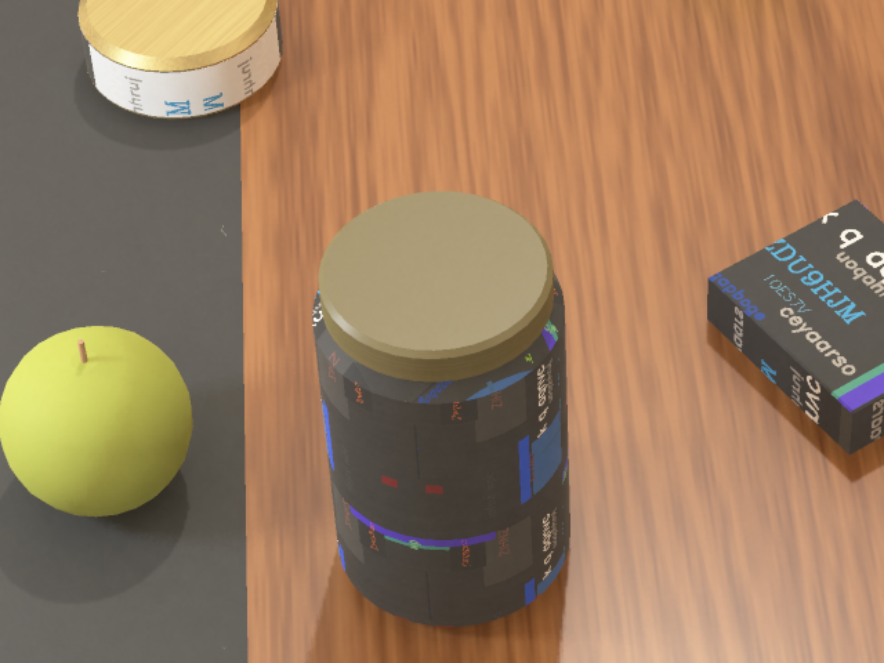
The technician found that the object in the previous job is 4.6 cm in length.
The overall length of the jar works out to 16 cm.
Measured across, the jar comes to 8 cm.
